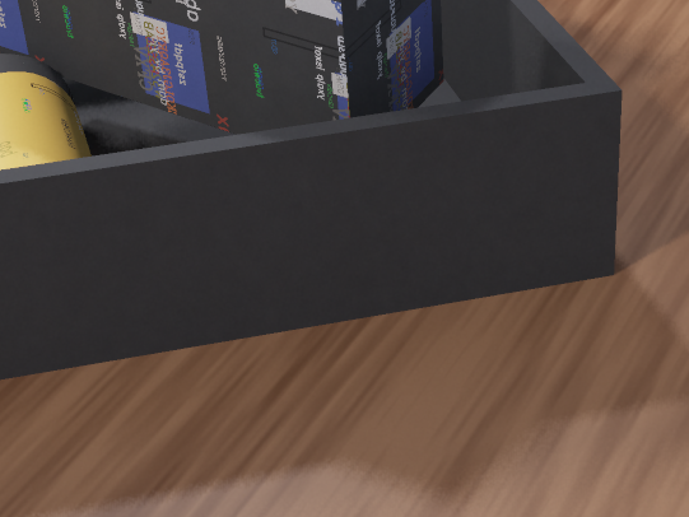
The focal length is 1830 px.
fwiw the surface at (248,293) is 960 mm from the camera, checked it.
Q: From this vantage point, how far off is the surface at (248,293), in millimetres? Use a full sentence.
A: The camera sees the surface at (248,293) at a depth of 960 mm.
